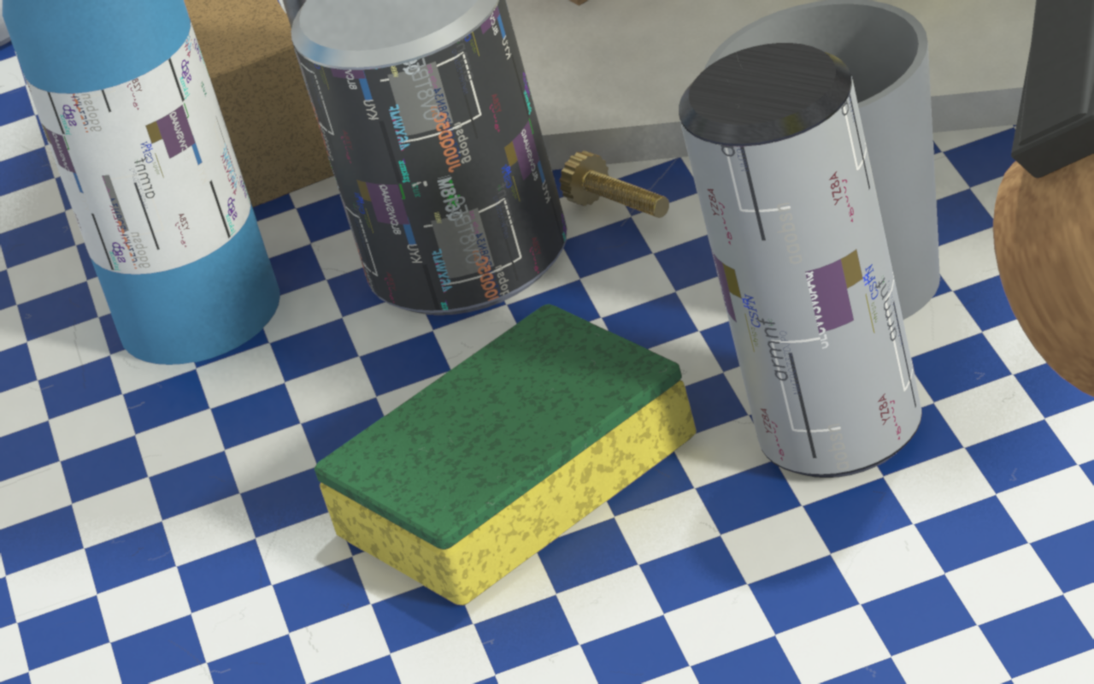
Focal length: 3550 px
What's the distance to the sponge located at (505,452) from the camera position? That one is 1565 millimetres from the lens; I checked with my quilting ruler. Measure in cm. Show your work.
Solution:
Depth = 156.5 cm (given)
So the depth is 156.5 cm.
